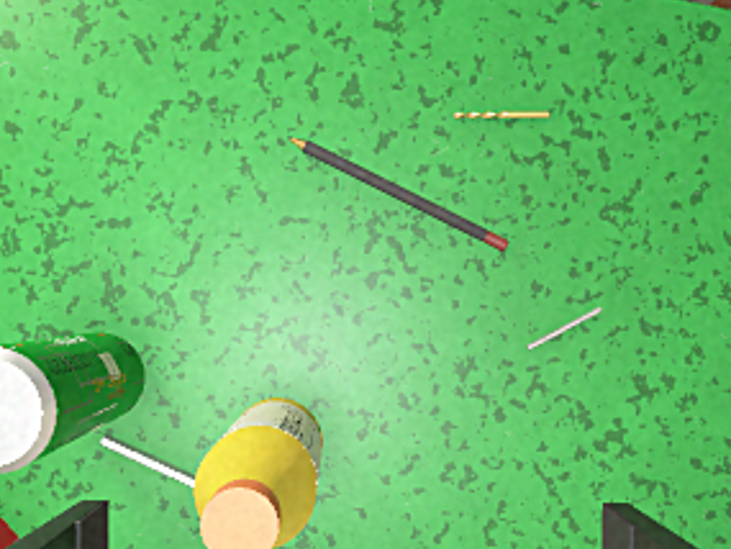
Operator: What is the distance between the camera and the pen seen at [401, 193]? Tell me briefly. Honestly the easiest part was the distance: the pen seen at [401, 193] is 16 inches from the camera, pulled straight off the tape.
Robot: 16 inches.
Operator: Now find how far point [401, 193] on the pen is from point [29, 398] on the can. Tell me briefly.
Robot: I get 9.1 inches.
